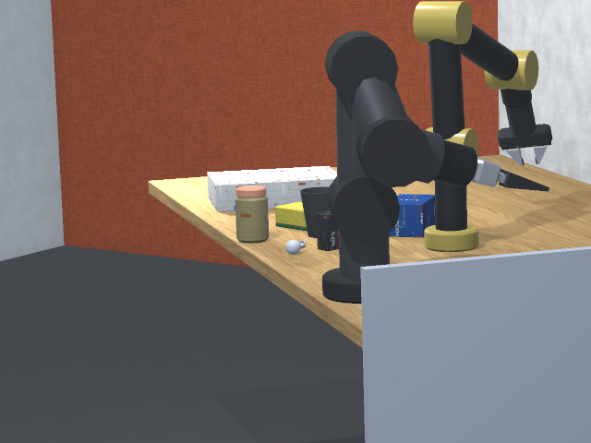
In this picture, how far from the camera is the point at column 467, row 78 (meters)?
6.14
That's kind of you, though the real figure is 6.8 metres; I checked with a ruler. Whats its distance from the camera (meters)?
6.8
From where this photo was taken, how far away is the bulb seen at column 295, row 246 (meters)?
3.64
